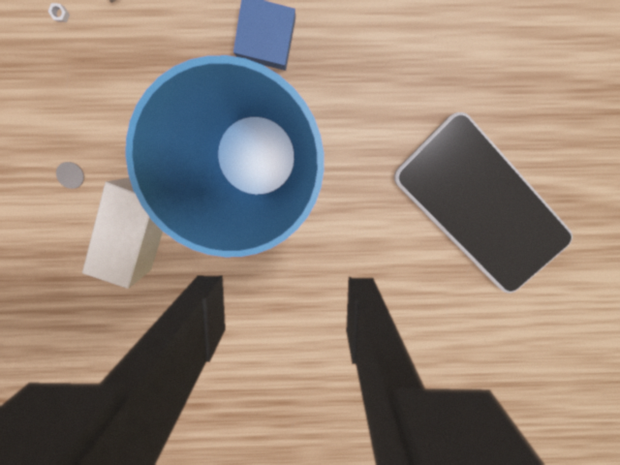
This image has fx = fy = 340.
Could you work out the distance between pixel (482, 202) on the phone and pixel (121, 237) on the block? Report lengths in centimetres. 26.4
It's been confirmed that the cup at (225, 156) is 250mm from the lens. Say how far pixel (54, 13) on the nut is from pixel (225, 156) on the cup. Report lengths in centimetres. 14.3
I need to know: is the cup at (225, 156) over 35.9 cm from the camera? no
